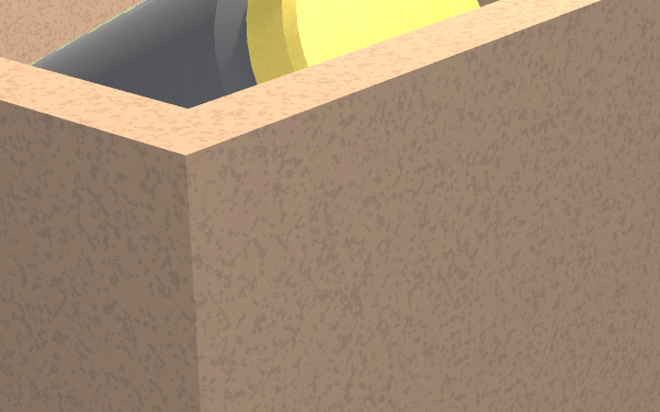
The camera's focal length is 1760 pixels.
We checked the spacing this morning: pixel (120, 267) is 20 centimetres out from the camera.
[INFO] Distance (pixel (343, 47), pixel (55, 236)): 8 centimetres
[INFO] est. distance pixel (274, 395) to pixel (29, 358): 3 centimetres
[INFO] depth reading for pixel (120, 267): 20 centimetres
